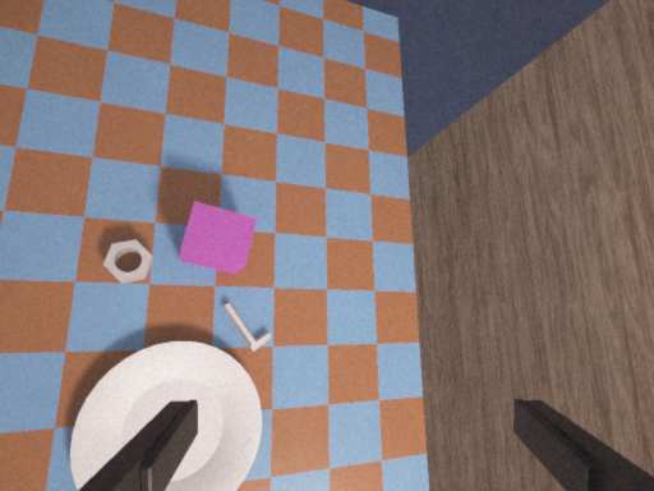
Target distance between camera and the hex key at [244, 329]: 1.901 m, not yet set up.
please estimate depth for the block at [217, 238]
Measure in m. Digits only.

0.307

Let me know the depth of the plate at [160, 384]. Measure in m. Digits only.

0.314

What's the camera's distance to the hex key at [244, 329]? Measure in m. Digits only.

0.345

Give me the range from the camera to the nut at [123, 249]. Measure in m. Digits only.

0.317

